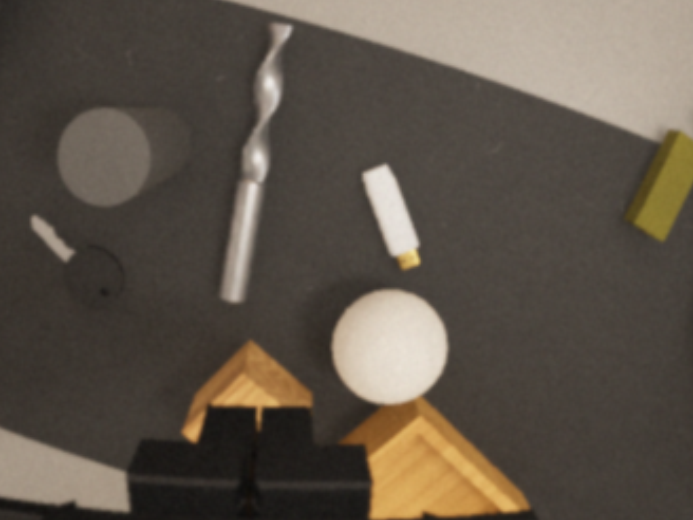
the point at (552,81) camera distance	24.6cm
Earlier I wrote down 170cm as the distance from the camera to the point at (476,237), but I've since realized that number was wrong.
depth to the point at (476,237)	25.7cm
